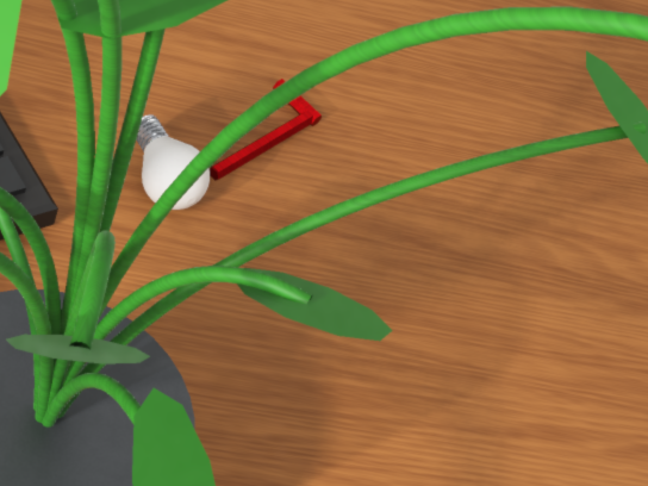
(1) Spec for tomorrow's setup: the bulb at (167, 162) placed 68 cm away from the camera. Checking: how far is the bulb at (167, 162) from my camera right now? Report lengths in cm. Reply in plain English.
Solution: 61.2 centimetres, roughly.
